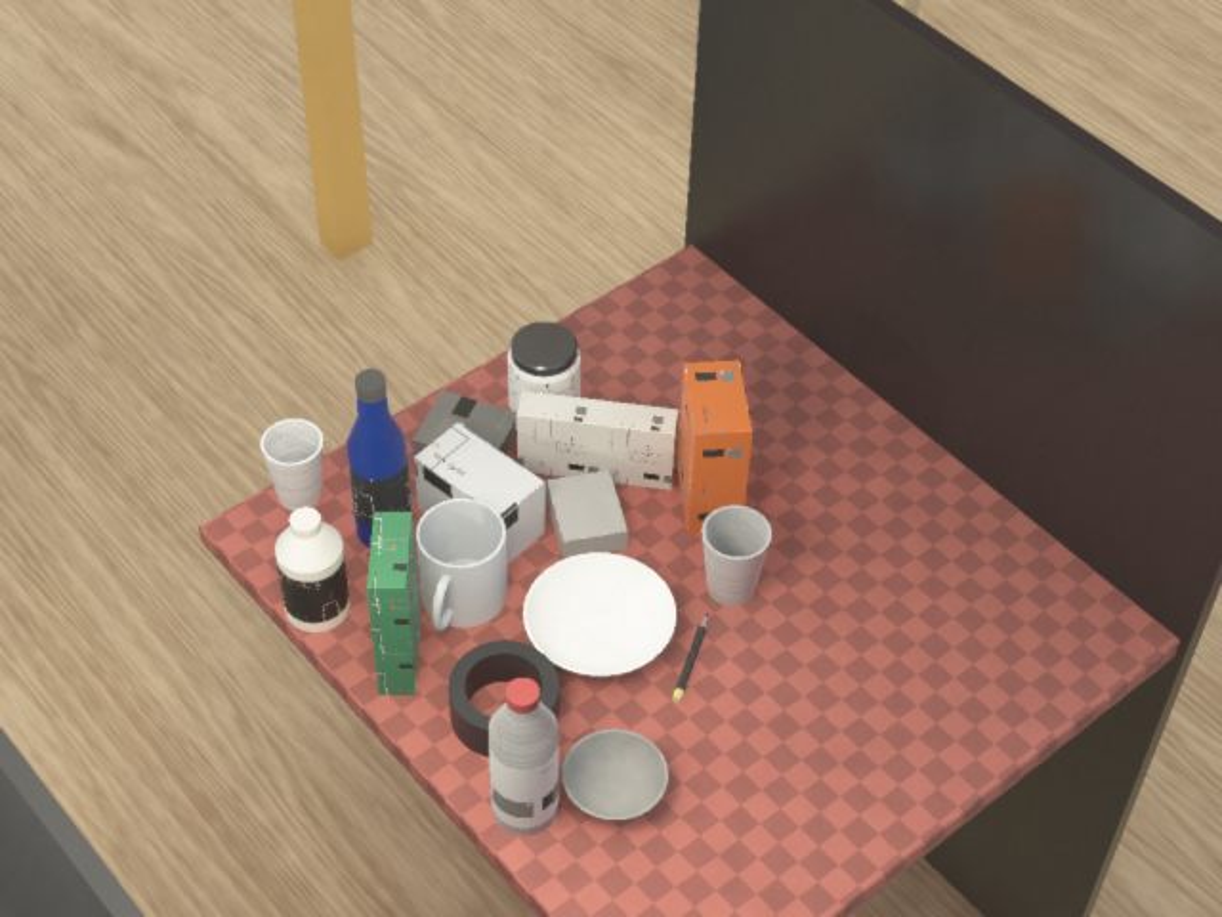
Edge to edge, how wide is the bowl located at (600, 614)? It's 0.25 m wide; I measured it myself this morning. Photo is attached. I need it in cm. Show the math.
True size = 25.0 cm (given)
No estimate is needed, so the answer is 25.0 cm.
